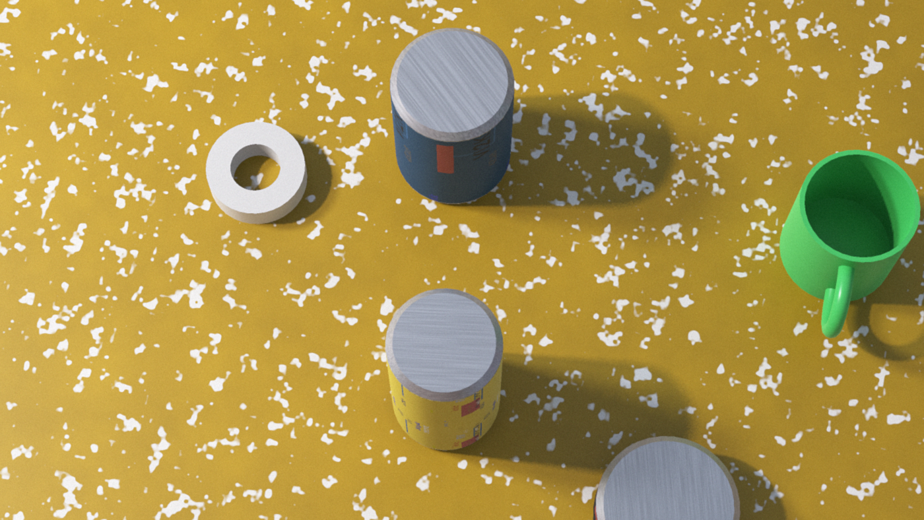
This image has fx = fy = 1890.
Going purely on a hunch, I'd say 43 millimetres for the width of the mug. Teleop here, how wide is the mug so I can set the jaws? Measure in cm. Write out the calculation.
Distance ~ 113.5 cm
Opposite edges: (793, 206), (891, 269)
Apparent size = sqrt((891 - 793)**2 + (269 - 206)**2) = 117 px
True size = distance * apparent size / focal length = 113.5 * 117 / 1890 = 7.0 cm
